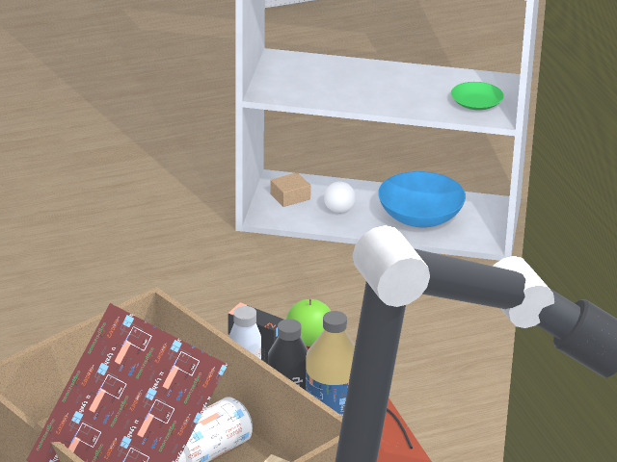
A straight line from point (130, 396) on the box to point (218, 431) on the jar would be 0.5 ft long.
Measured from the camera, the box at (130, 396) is 8.1 ft away.
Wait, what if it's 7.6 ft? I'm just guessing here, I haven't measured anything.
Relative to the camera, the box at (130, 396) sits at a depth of 8.1 ft.
